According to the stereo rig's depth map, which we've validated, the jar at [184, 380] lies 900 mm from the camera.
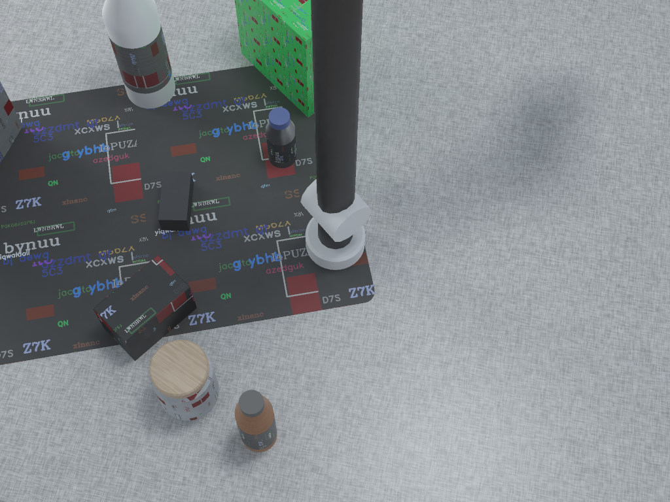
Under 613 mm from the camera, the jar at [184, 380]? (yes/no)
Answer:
No
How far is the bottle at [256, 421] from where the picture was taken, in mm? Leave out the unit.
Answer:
873
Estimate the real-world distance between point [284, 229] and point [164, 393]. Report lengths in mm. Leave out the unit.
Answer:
244
